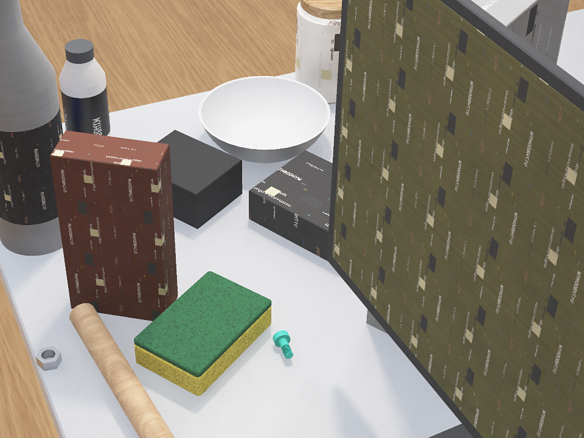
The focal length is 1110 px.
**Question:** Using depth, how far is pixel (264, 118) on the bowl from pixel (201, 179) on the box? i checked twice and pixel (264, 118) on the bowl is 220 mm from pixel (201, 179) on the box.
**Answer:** 220 mm

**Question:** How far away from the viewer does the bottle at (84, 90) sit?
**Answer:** 1417 mm

